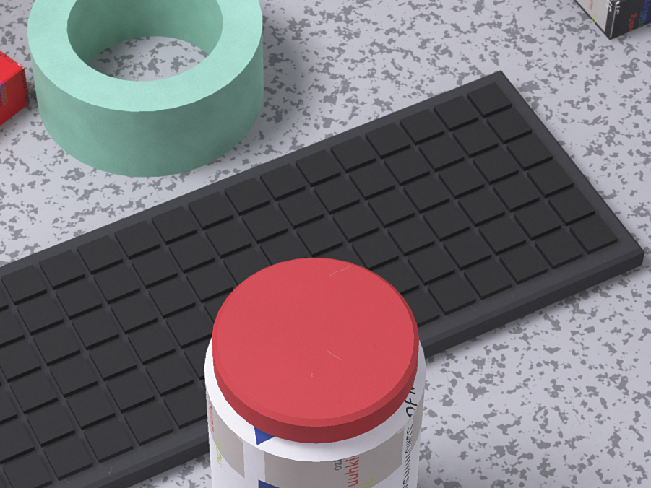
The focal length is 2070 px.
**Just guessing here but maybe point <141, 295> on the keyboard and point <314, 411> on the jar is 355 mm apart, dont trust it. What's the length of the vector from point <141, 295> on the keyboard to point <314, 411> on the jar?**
about 216 mm

